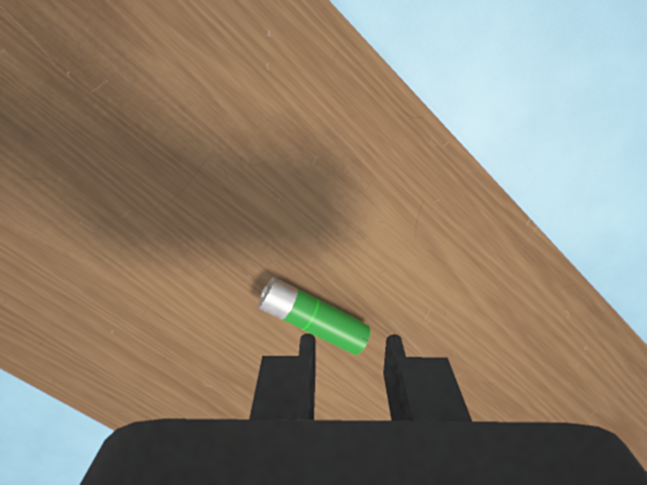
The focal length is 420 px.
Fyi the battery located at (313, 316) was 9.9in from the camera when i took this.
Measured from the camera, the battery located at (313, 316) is 9.9in away.
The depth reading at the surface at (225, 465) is 3.5in.
